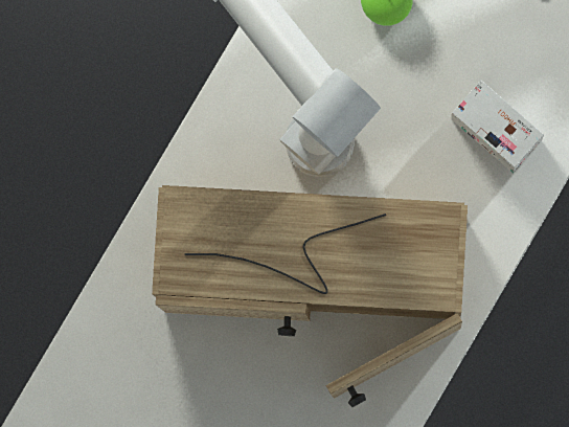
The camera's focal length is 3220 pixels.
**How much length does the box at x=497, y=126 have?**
approx. 0.12 m

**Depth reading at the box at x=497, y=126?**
approx. 4.69 m

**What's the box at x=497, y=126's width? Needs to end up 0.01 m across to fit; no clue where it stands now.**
approx. 0.07 m

